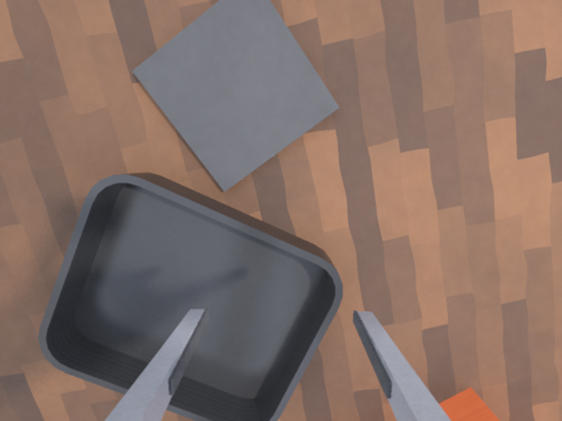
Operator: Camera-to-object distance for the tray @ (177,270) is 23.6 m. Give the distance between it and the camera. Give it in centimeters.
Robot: That 23.6 m doesn't fit this picture. I'd estimate 23.6 cm.
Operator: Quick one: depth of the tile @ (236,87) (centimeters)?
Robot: Somewhere near 20.8 cm.
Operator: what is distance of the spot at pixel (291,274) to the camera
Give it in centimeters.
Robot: Roughly 23.9 cm.
